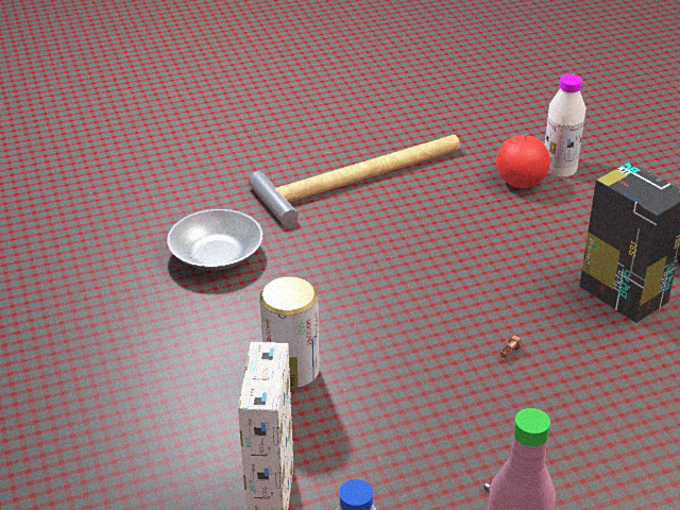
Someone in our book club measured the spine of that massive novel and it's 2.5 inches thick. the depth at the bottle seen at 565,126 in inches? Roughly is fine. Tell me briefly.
The bottle seen at 565,126 has a depth from the camera of 65 inches.

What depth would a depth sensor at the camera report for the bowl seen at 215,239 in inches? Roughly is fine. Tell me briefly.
Along the camera's viewing axis, the bowl seen at 215,239 is 63 inches out.

